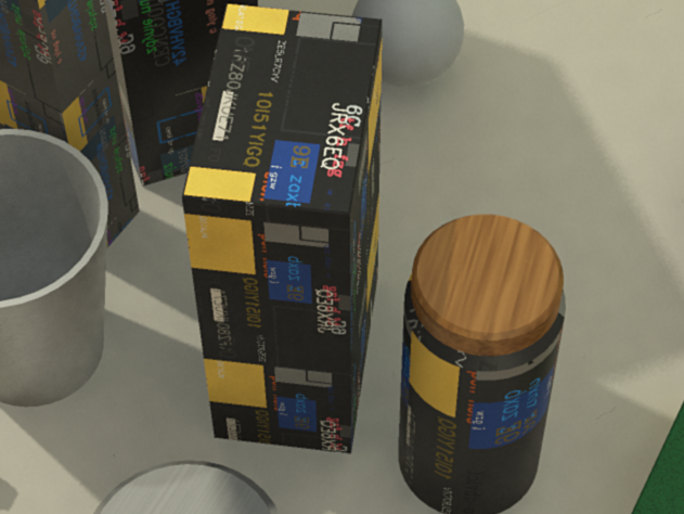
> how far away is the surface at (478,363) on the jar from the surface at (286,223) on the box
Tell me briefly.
Approximately 88 mm.
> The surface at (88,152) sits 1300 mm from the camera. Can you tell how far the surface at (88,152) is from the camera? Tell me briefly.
From what you told me, 1300 mm.
